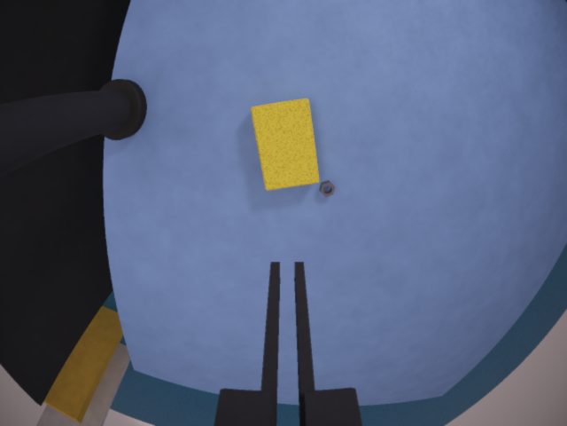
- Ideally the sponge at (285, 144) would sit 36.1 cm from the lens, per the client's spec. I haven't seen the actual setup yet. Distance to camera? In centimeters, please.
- 30.9 cm
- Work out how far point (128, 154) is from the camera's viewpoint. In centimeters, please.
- 33.5 cm
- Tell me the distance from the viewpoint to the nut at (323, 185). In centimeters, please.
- 35 cm
